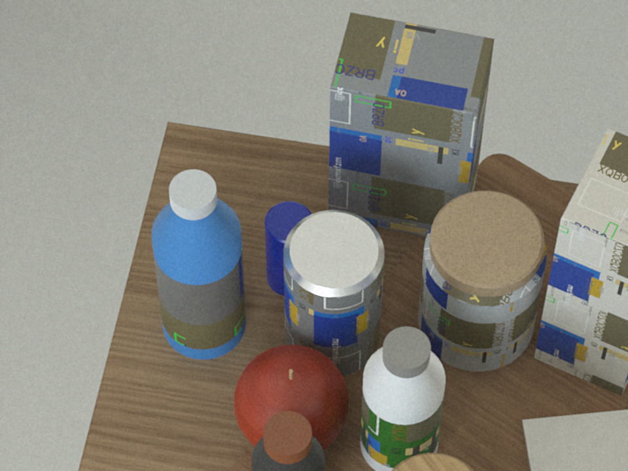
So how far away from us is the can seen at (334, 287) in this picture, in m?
1.4 m
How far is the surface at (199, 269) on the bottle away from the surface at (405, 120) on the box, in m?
0.17 m
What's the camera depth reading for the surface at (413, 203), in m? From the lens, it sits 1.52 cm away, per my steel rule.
It looks closer to 1.52 m, so I'd double-check that 1.52 cm.
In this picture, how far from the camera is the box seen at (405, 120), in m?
1.44 m
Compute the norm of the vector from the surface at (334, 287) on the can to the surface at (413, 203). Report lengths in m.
0.15 m
